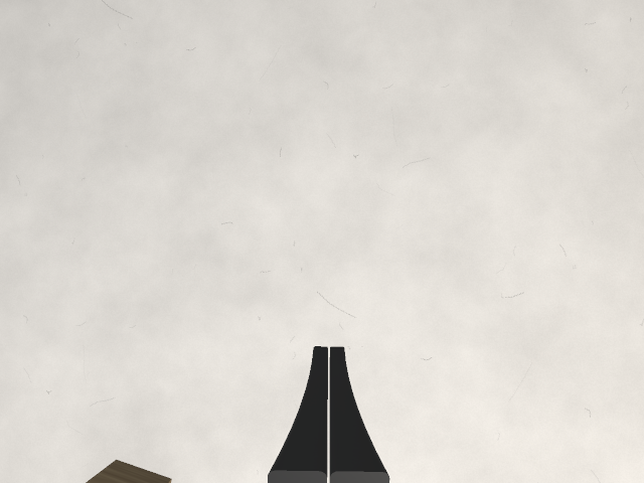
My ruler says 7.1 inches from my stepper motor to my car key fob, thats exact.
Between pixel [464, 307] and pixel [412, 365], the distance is 1.9 inches.
